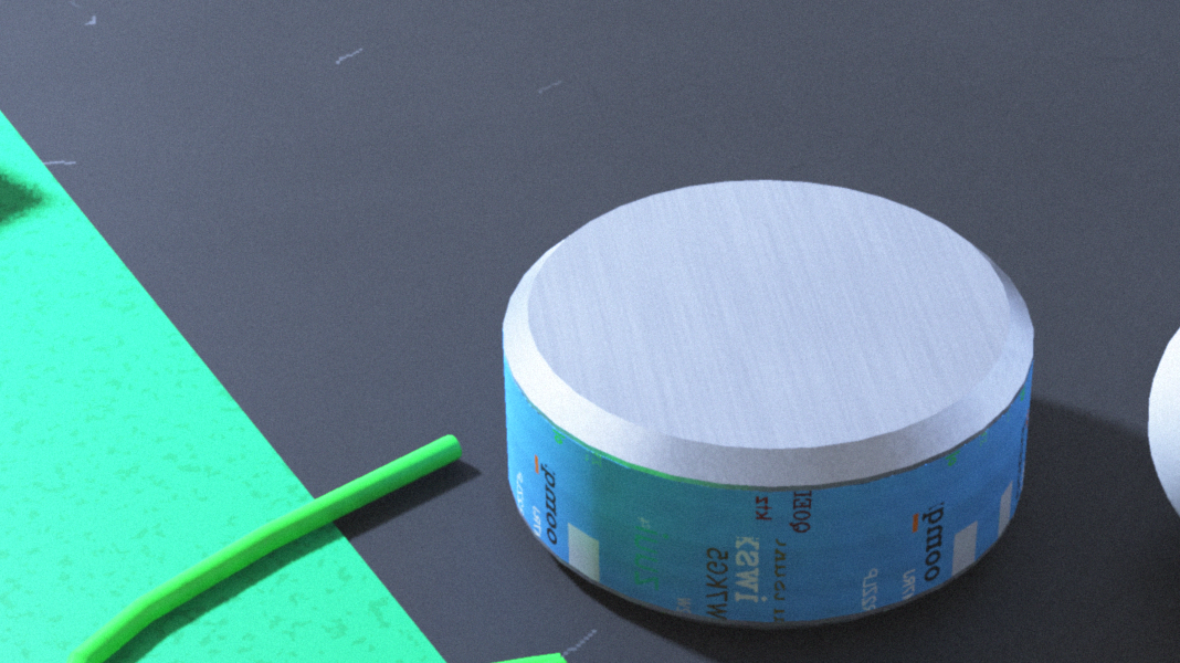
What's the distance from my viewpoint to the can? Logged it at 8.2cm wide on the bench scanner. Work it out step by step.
Real span = 8.2 cm, as given
Opposite edges: (506, 404), (1029, 404)
Span in the image = 1029 - 506 = 523 px
Focal length ≈ 2870 px
Distance = focal length * real span / span in the image = 2870 * 8.2 / 523 = 45.0 cm
